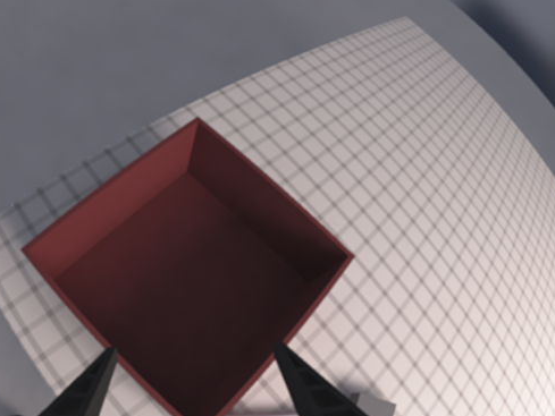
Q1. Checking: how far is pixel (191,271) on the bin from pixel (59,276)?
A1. approximately 12.9 centimeters

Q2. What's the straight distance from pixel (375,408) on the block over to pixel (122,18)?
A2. approximately 195.8 centimeters

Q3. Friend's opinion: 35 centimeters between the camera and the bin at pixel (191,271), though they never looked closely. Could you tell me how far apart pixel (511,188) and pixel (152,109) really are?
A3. approximately 127 centimeters

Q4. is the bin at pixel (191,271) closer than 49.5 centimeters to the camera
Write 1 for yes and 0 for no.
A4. 1

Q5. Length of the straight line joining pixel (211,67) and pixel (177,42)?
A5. approximately 23.6 centimeters

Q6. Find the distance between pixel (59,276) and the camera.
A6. approximately 29.5 centimeters

